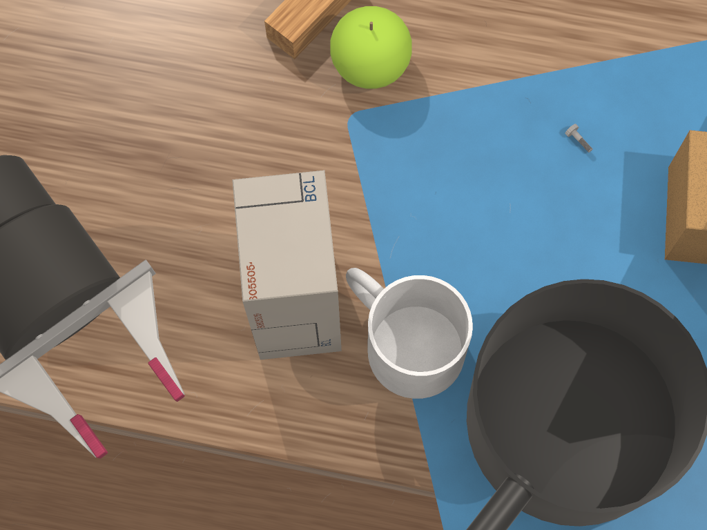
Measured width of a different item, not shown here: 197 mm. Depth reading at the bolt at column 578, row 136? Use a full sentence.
The camera sees the bolt at column 578, row 136 at a depth of 1089 mm.
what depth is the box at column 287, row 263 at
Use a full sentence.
The camera depth at the box at column 287, row 263 is 894 mm.
